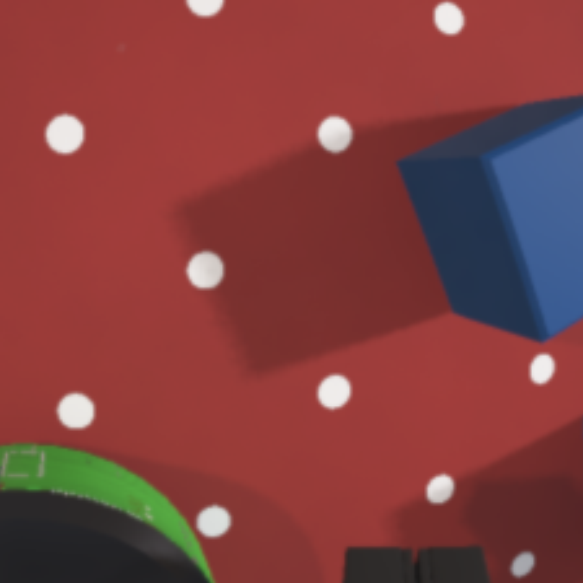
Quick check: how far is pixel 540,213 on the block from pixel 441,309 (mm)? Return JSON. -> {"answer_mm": 49}
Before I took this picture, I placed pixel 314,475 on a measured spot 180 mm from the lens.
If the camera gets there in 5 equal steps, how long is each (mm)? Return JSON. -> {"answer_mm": 36}
